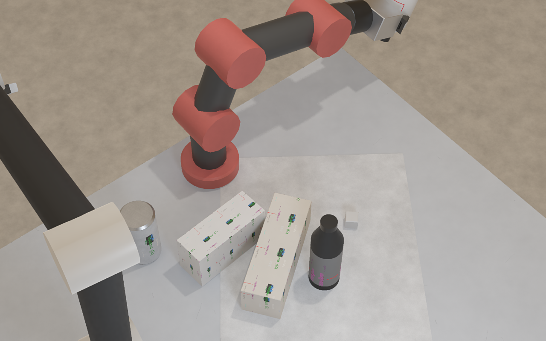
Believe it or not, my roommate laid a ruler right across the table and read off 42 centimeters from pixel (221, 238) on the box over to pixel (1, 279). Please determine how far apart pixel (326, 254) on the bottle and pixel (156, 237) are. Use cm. 32 centimeters
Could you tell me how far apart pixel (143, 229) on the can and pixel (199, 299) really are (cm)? 17 centimeters
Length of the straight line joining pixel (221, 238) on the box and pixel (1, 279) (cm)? 42 centimeters
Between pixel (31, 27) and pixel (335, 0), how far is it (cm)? 116 centimeters
